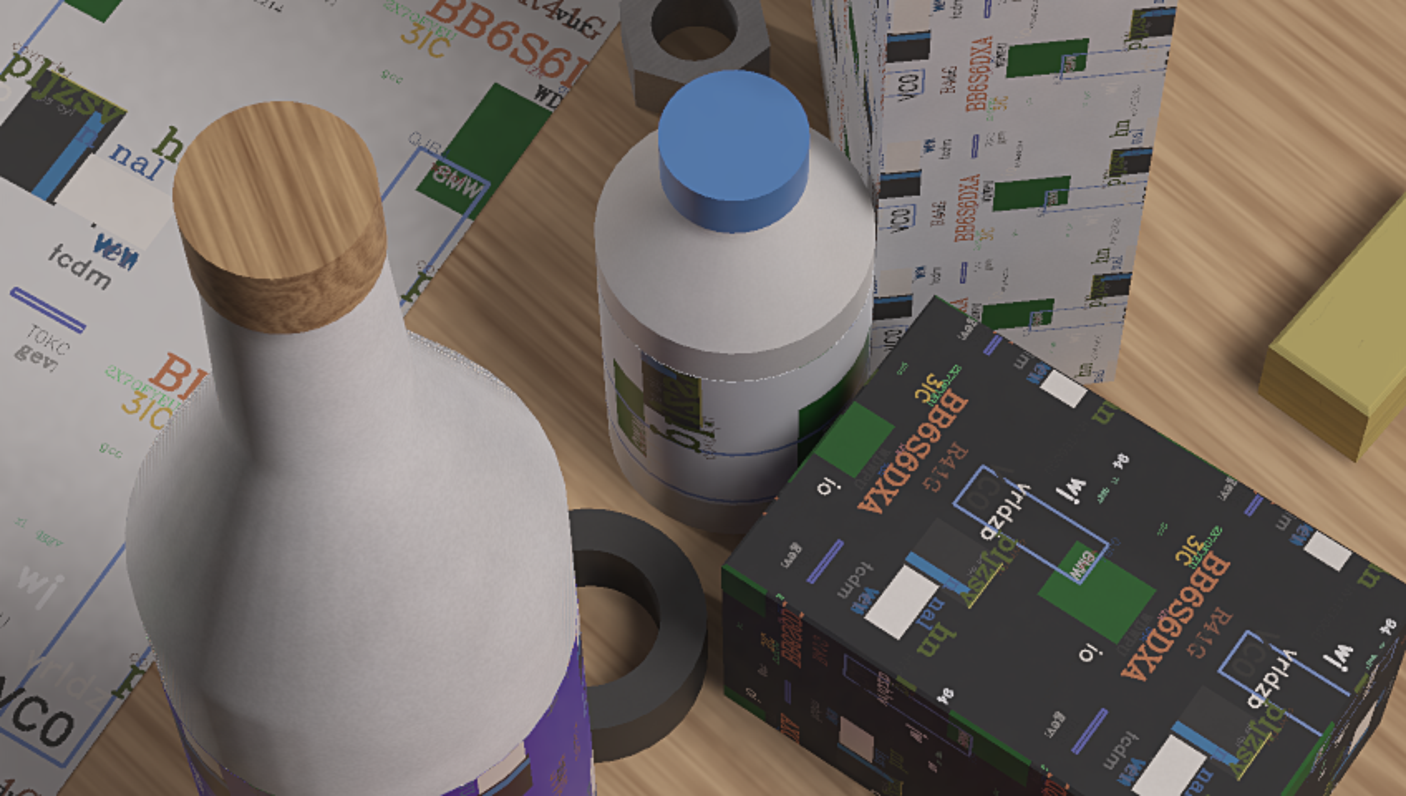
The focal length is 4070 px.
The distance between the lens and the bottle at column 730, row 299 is 816 mm.
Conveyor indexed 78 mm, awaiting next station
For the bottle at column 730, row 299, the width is 56 mm.
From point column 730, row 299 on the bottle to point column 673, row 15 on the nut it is 154 mm.
